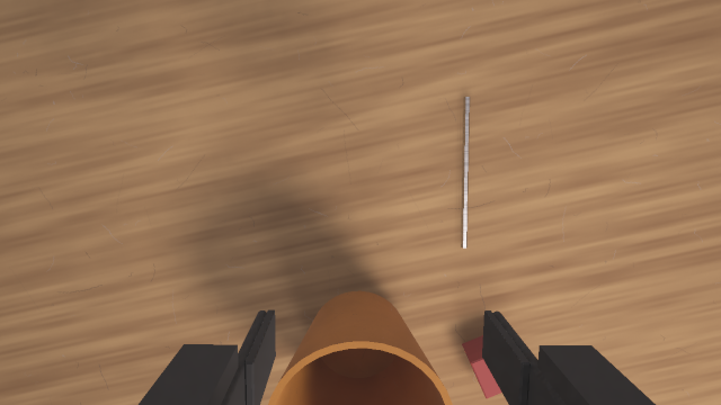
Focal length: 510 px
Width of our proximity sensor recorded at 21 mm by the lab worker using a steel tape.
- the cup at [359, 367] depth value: 300 mm.
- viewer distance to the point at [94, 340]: 299 mm.
